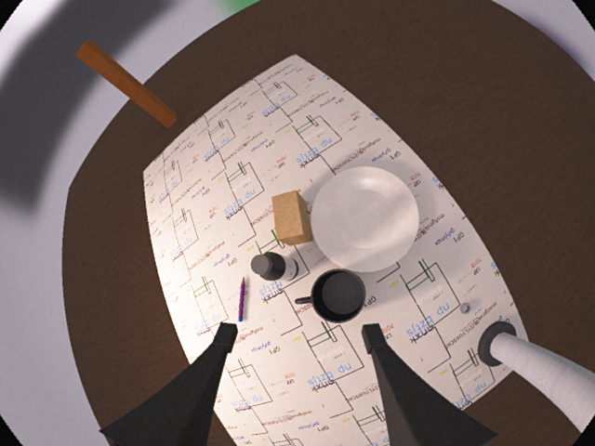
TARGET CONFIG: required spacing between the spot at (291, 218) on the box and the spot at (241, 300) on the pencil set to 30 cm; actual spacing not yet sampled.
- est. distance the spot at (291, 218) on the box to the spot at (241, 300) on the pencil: 20.6 cm
